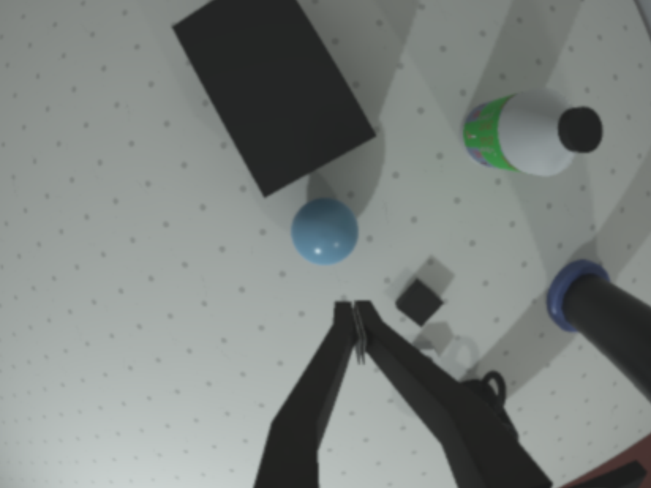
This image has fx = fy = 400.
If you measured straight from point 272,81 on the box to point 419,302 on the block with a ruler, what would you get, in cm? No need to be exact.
27
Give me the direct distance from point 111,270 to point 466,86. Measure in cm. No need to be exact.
47
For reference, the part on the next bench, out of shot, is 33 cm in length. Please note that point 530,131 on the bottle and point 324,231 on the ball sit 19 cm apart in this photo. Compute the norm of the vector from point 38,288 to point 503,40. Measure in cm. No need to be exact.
67
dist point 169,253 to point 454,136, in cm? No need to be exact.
34
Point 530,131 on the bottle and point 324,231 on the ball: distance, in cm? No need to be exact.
19
